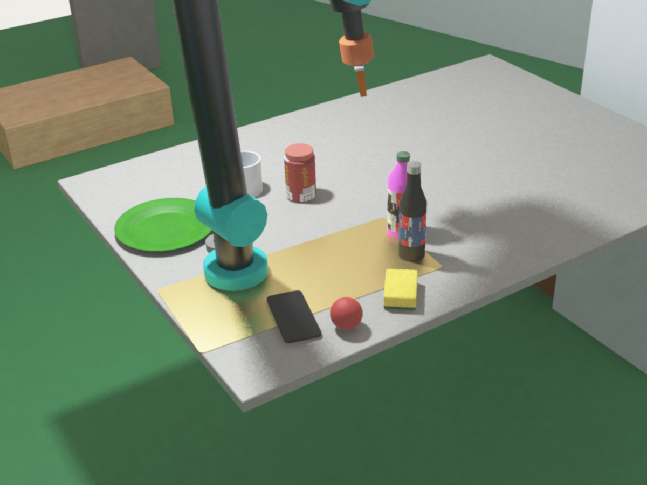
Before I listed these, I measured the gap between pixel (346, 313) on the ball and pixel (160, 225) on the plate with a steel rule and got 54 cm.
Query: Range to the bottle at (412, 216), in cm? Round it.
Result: 180
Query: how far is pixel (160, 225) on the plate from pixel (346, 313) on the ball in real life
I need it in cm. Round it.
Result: 54
